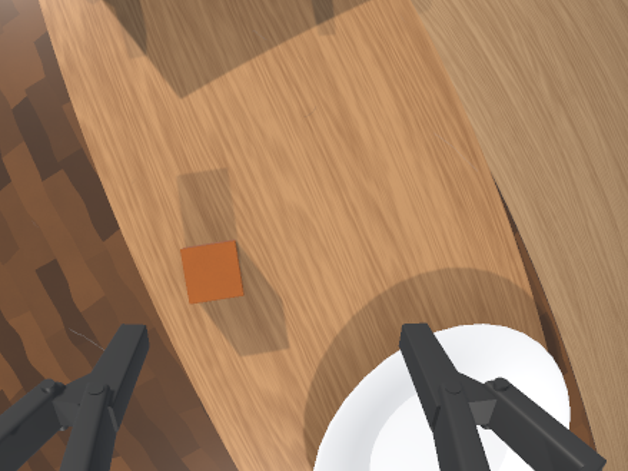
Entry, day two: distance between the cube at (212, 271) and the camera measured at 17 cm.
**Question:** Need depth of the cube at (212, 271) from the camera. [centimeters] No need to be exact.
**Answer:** 17 cm.

